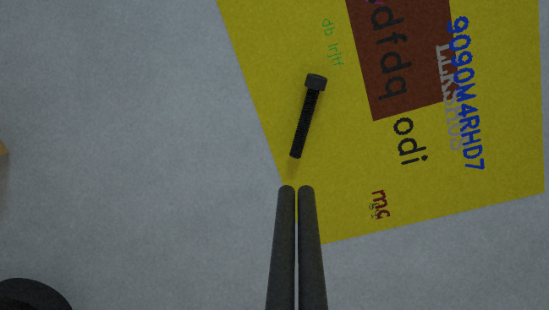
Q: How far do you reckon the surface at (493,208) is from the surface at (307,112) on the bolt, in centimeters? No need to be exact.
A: 19 cm
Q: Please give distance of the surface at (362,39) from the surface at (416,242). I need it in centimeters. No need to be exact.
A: 19 cm
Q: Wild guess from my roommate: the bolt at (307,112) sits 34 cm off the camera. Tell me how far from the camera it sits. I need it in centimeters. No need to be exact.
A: 21 cm
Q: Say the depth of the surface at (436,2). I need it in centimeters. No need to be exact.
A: 19 cm
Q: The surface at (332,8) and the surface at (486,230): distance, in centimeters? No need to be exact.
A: 23 cm
